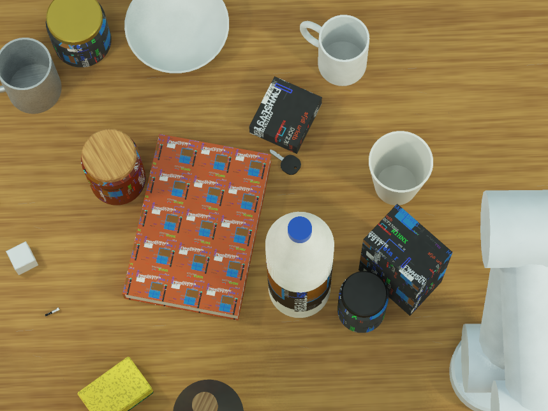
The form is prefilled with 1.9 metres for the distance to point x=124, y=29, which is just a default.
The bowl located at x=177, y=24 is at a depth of 2.3 metres.
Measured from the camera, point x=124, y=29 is 2.31 metres away.
